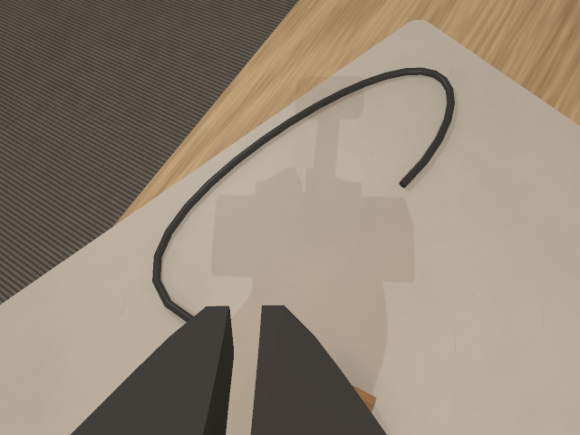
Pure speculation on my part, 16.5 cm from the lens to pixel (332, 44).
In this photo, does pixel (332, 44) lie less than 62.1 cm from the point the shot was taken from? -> yes
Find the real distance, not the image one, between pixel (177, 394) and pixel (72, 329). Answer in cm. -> Going straight from pixel (177, 394) to pixel (72, 329) covers 31.3 cm.
